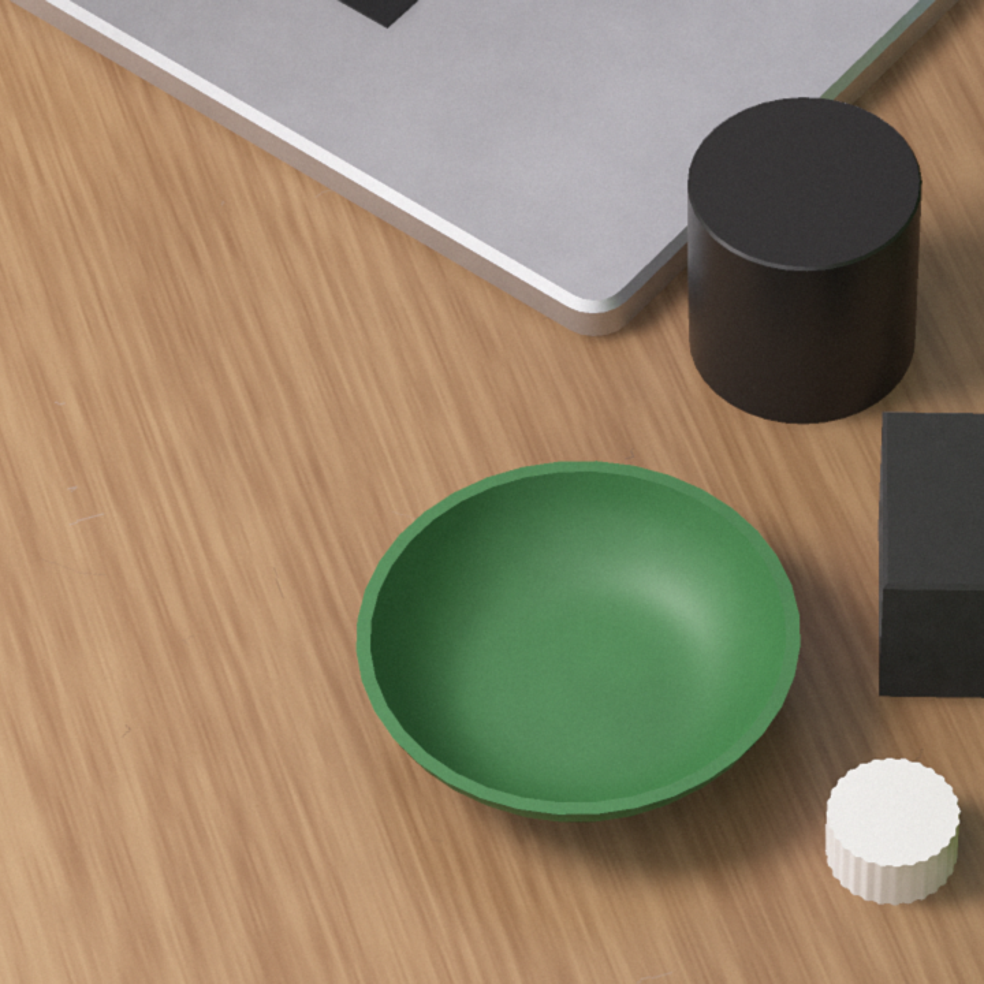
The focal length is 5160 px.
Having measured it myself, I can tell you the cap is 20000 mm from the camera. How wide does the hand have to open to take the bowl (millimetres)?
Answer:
93 mm.
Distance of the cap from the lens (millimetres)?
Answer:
20000 mm can't be right. It looks like about 1068 mm.
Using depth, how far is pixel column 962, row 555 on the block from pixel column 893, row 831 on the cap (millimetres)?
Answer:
60 mm.
